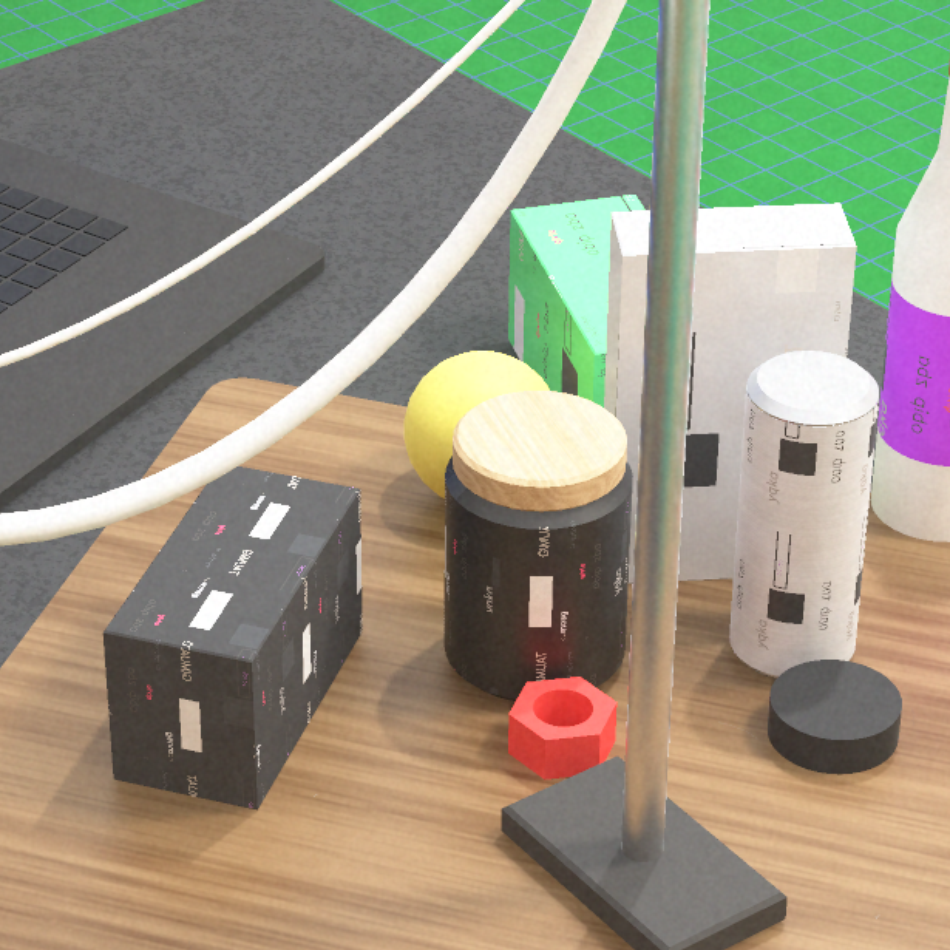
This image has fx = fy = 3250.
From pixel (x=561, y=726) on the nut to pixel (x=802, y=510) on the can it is 0.4 feet.
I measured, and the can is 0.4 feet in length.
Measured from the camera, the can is 3.9 feet away.
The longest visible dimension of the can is 0.4 feet.
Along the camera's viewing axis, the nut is 3.9 feet out.
